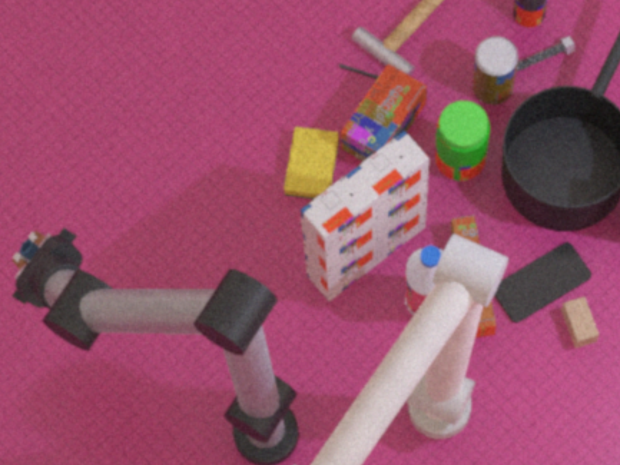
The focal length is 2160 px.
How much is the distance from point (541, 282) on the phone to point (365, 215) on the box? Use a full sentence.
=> Taking depth into account, point (541, 282) on the phone and point (365, 215) on the box are 36 centimetres apart.
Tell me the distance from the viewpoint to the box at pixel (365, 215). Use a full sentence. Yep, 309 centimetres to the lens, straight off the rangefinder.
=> The camera sees the box at pixel (365, 215) at a depth of 309 centimetres.
